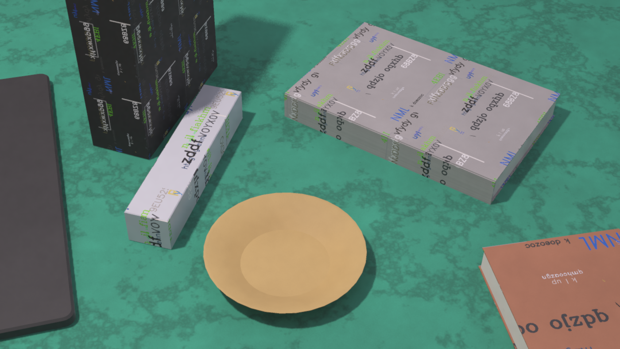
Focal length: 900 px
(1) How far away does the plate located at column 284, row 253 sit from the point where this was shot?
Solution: 80.1 cm.
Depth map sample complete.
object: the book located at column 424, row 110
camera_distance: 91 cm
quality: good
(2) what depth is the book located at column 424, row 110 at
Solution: 91 cm.
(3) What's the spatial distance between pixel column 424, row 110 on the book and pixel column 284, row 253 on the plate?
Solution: 22.3 cm.
